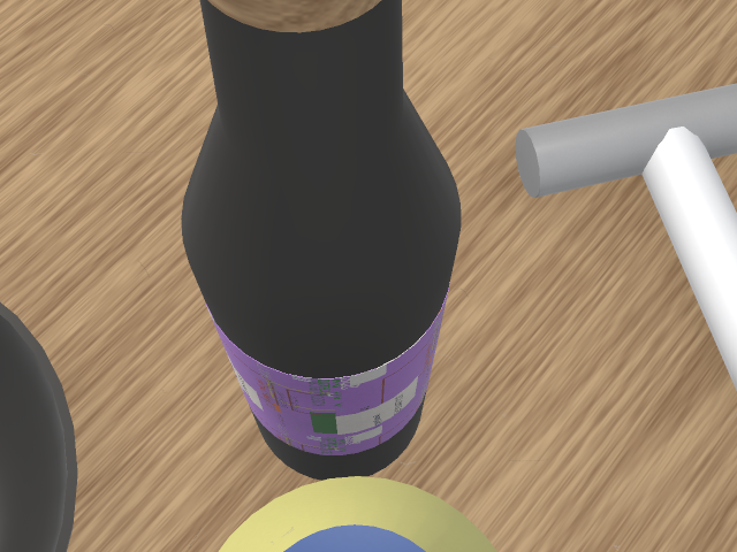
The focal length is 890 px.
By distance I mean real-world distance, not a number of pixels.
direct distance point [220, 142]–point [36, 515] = 0.181m
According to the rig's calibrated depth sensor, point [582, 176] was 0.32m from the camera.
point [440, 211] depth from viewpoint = 0.168m
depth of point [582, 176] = 0.32m
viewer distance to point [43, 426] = 0.274m
